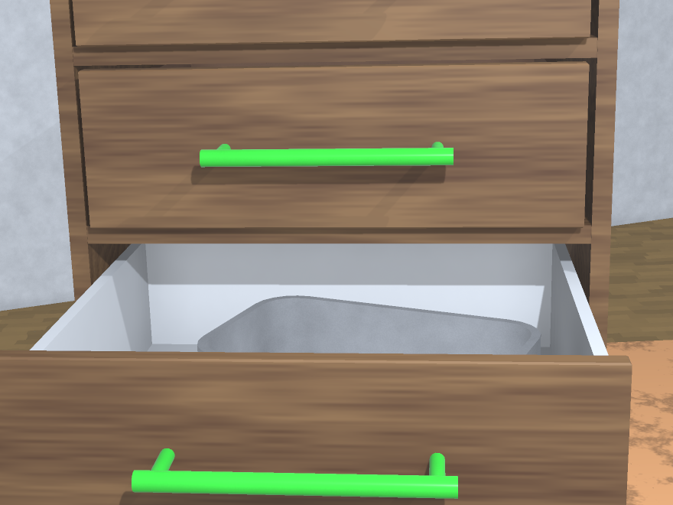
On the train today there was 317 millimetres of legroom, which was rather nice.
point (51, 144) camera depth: 4015 millimetres
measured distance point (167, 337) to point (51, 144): 3223 millimetres
